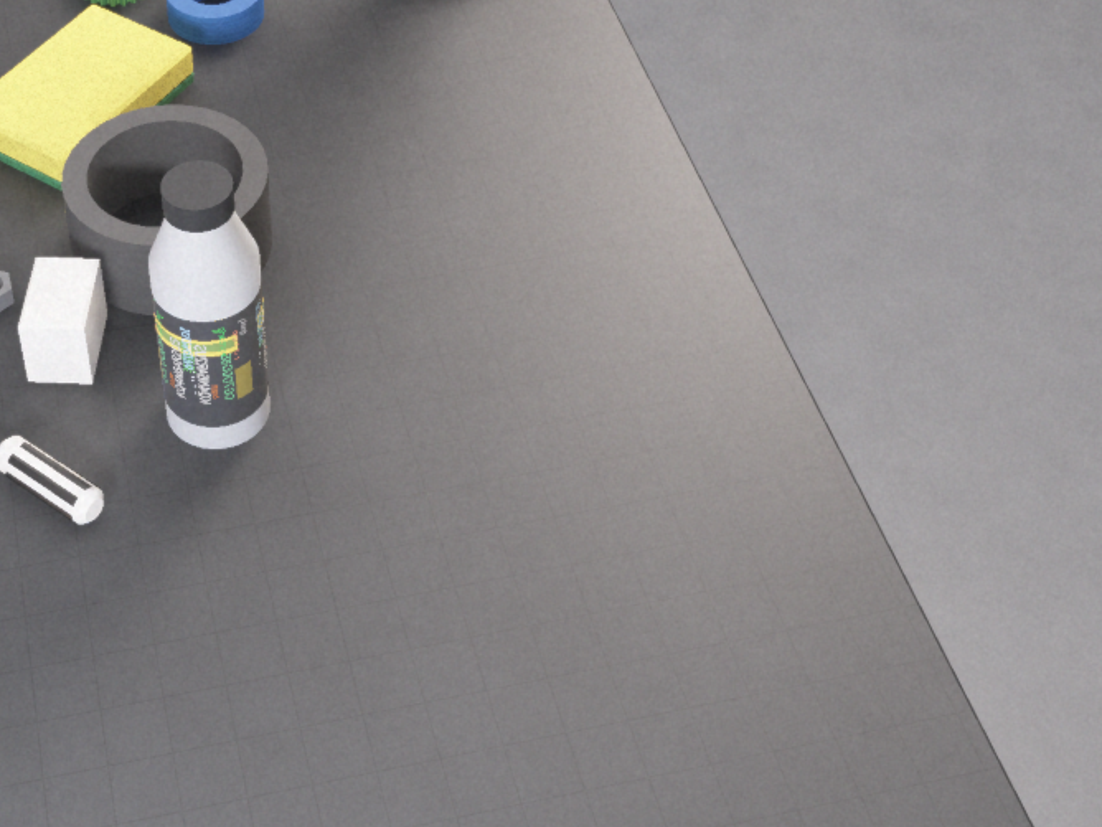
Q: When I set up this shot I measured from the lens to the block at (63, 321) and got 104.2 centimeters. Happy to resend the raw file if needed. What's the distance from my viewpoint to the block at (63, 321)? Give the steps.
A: Depth ≈ 104.2 cm (from the question)
No estimate is needed, so the answer is 104.2 cm.
